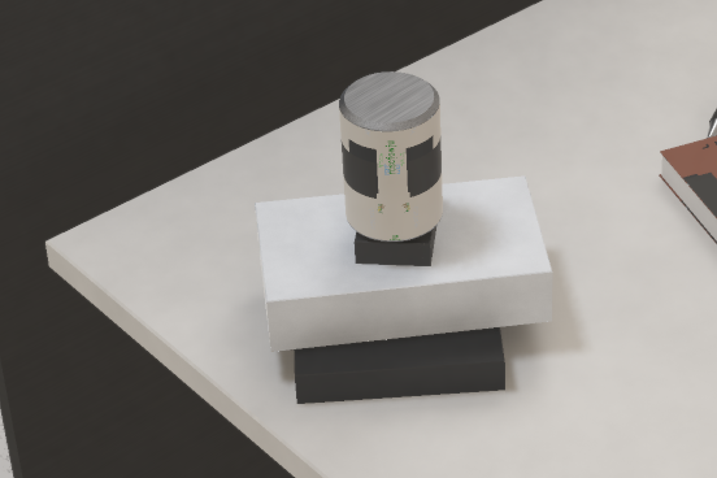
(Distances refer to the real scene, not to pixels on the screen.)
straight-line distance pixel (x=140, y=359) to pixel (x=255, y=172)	0.3 m
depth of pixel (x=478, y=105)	2 m
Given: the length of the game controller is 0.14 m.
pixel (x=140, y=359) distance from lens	2.2 m
